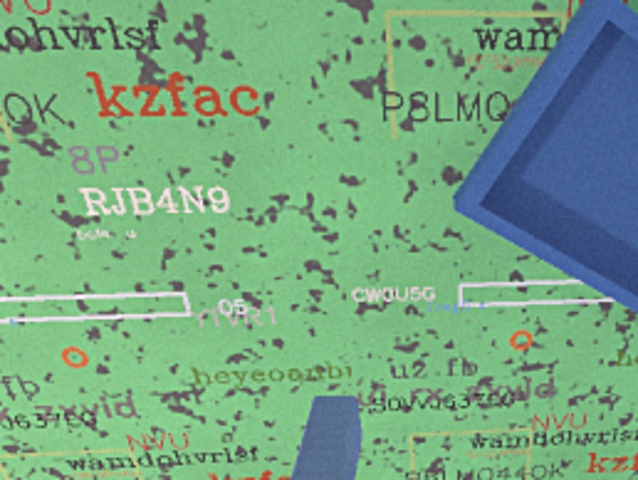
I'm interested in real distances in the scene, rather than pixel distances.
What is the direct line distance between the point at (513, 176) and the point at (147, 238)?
The Euclidean distance from the point at (513, 176) to the point at (147, 238) measures 12.6 cm.

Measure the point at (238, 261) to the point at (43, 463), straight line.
The direct distance between the point at (238, 261) and the point at (43, 463) works out to 13.4 cm.

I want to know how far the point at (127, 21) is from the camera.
The scene depth at the point at (127, 21) is 22.4 cm.

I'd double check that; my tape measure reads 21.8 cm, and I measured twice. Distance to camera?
The distance from the camera to the point at (127, 21) is 21.8 cm.

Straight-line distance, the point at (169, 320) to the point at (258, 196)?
Between the point at (169, 320) and the point at (258, 196), the distance is 6.1 cm.

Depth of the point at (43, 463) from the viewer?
Relative to the camera, the point at (43, 463) sits at a depth of 30.5 cm.

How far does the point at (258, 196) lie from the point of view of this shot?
The distance from the camera to the point at (258, 196) is 23.8 cm.

